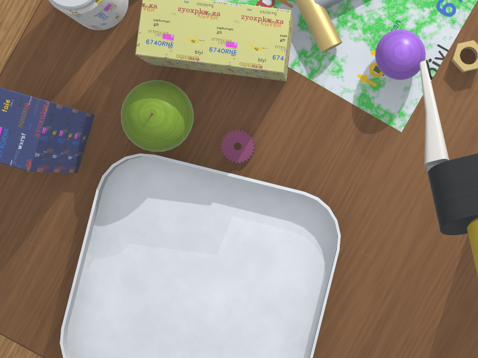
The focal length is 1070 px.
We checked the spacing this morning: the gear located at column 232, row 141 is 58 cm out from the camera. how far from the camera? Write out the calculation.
Distance from the camera ≈ 58.0 cm (your figure)
No estimate is needed, so the answer is 58.0 cm.
